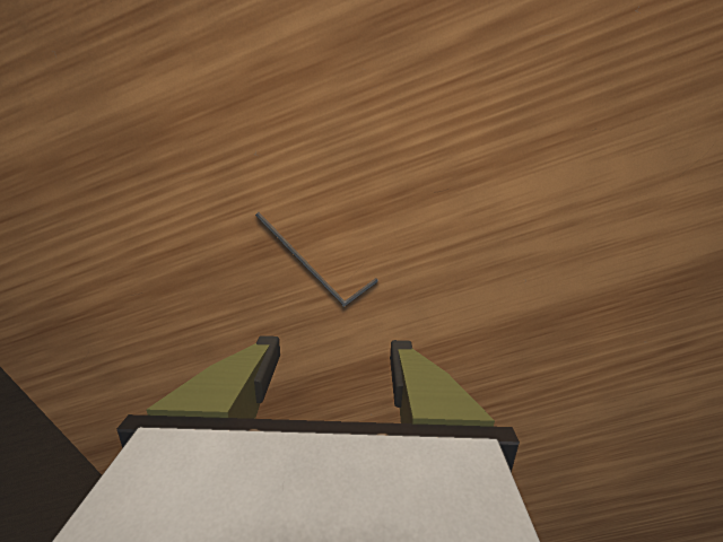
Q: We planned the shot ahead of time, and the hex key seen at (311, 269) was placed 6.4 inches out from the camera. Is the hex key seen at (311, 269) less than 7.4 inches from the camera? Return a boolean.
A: true
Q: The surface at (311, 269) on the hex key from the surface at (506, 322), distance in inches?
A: ~4 inches
